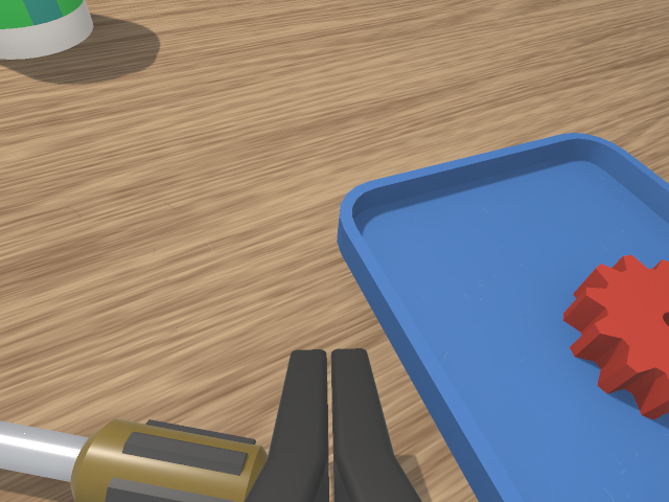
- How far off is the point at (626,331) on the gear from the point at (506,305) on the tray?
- It's about 3.3 cm.
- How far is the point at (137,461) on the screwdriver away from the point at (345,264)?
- roughly 8.6 cm
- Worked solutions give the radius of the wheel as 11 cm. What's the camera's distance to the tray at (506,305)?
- Looks like 14.2 cm.
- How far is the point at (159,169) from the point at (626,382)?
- The distance is about 17.6 cm.
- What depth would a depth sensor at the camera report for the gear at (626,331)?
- Roughly 12.1 cm.
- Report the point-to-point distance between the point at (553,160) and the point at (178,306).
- Roughly 16.8 cm.
